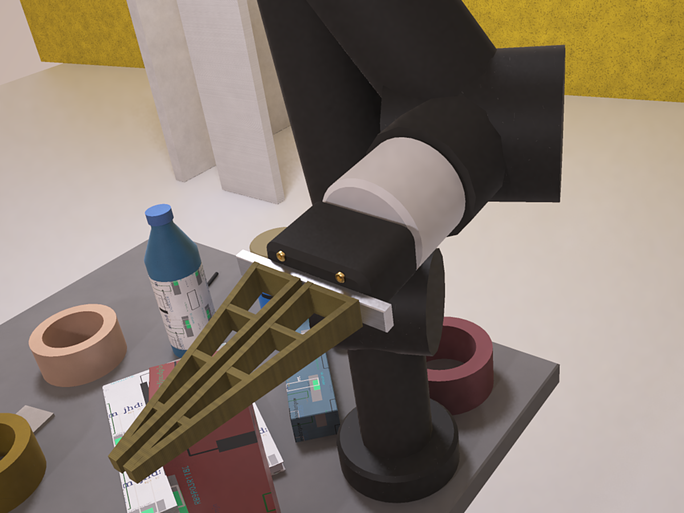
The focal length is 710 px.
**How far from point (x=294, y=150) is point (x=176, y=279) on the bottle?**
around 238.4 centimeters

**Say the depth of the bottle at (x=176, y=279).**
around 82.4 centimeters

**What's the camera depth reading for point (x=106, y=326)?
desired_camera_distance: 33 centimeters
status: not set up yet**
around 88.3 centimeters

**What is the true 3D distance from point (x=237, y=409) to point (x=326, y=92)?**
around 22.7 centimeters

